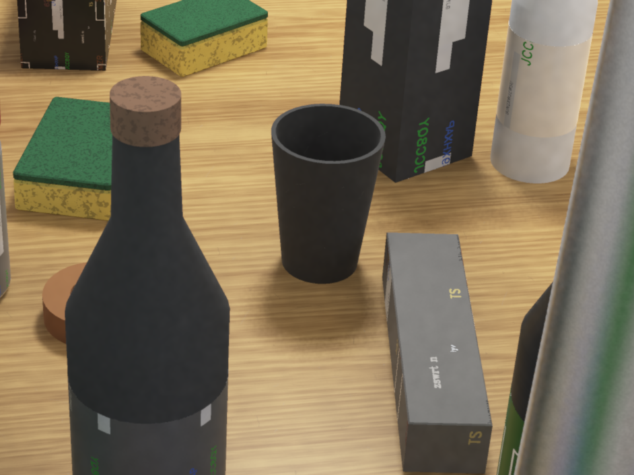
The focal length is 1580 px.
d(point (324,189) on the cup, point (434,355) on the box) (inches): 5
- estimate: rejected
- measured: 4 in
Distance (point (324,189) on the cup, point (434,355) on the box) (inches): 4
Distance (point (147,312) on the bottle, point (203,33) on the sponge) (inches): 18
